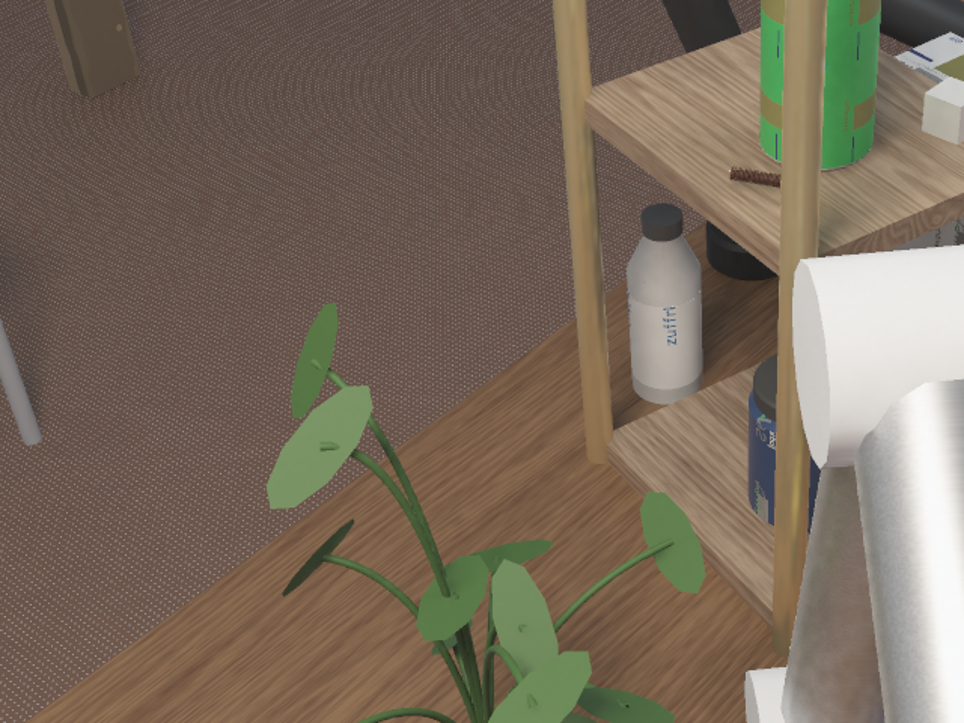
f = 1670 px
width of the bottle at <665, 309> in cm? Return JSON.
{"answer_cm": 5.3}
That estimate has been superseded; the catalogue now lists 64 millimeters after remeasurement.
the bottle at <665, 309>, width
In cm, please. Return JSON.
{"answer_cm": 6.4}
